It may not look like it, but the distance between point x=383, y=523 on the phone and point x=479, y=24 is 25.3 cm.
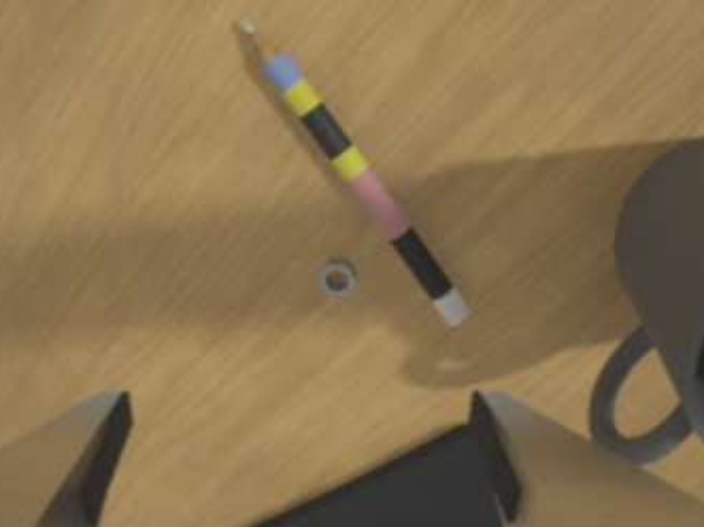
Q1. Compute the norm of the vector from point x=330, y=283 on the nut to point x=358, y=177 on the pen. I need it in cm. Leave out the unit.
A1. 5.3

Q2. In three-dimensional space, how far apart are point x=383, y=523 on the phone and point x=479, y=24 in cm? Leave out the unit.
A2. 25.3

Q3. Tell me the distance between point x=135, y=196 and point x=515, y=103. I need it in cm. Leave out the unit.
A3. 16.9

